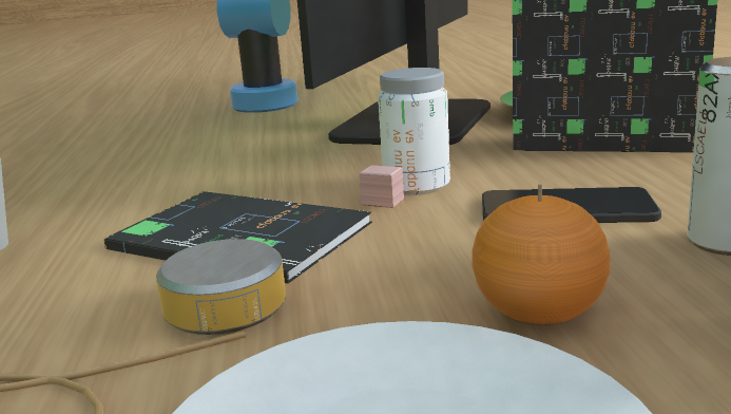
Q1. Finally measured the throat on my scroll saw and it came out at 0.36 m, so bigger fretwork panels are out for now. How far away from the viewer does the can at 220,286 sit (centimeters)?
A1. The can at 220,286 sits 46.3 centimeters from the camera.

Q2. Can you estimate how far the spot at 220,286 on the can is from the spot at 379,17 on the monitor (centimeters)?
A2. Going straight from the spot at 379,17 on the monitor to the spot at 220,286 on the can covers 46.2 centimeters.

